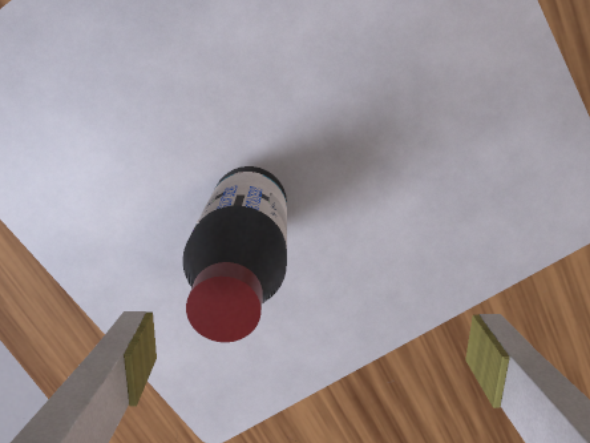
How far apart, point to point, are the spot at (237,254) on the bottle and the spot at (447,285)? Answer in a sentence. Measured in 3D, the distance from the spot at (237,254) on the bottle to the spot at (447,285) is 20 centimetres.
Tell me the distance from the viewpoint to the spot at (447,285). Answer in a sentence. The spot at (447,285) has a depth from the camera of 35 centimetres.
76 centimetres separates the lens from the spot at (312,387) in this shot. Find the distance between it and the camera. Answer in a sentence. The spot at (312,387) has a depth from the camera of 76 centimetres.
